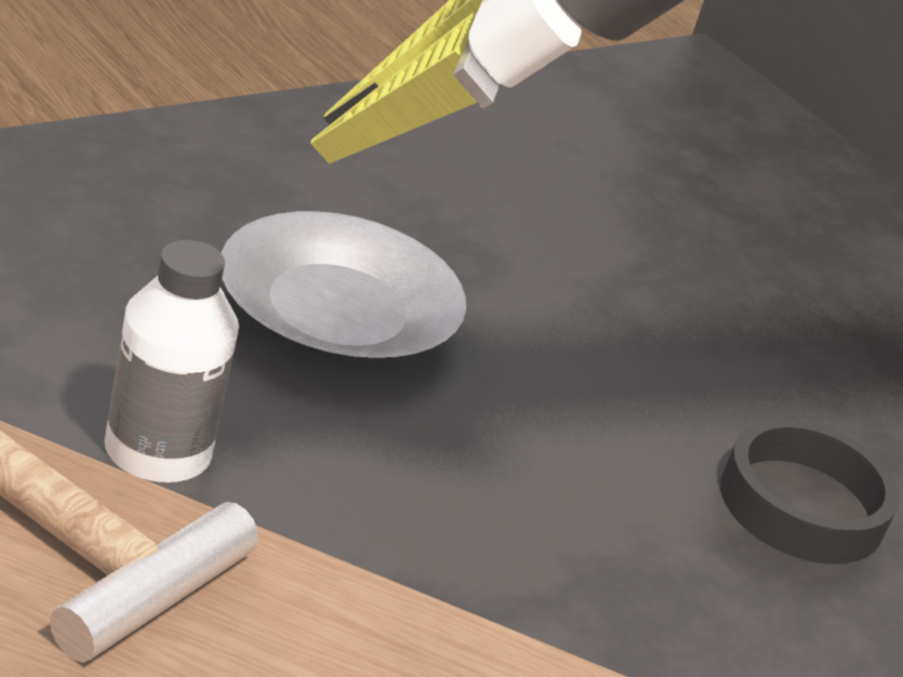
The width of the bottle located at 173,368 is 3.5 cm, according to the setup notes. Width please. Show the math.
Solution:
Real span: about 3.5 cm (given)
Answer: 3.5 cm
